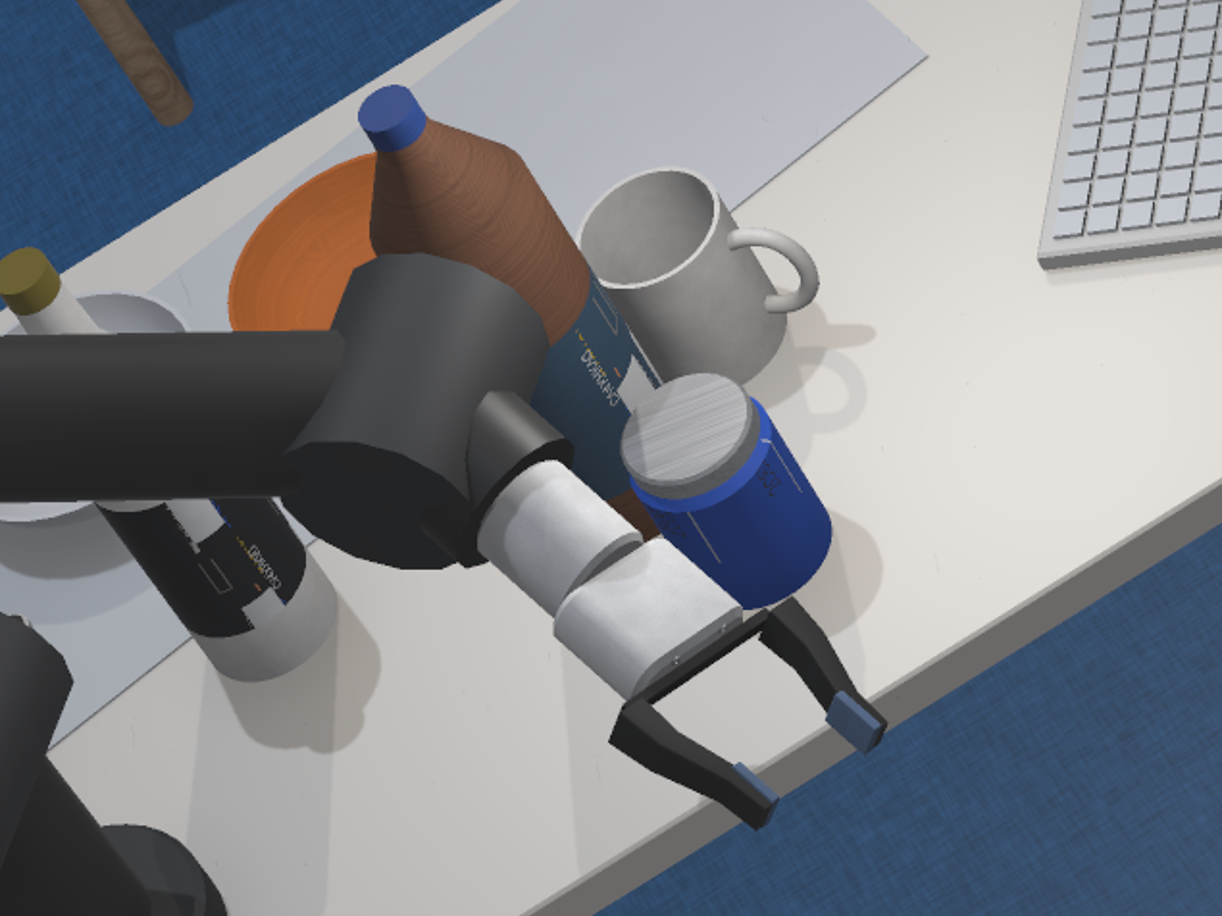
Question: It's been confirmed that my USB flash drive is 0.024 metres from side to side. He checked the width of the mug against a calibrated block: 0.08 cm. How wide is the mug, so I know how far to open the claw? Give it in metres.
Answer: 0.08 cm can't be right. It looks like about 0.08 metres.

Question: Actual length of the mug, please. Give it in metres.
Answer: 0.12 metres

